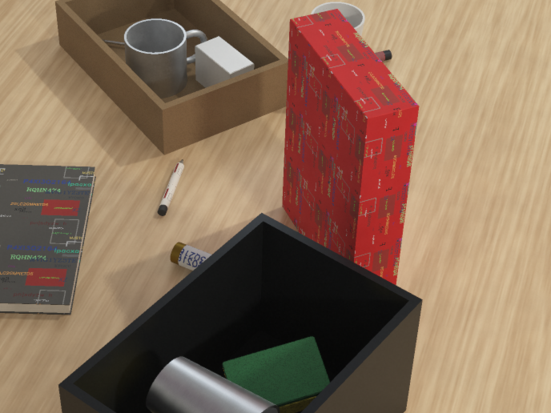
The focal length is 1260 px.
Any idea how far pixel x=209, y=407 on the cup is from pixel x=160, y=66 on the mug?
roughly 677 mm

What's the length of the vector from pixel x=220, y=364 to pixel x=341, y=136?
roughly 283 mm

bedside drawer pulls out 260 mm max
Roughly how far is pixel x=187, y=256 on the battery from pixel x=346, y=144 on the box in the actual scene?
roughly 261 mm

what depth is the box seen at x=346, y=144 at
roughly 1336 mm

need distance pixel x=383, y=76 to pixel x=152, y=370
roughly 387 mm

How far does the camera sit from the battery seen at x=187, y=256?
roughly 1481 mm

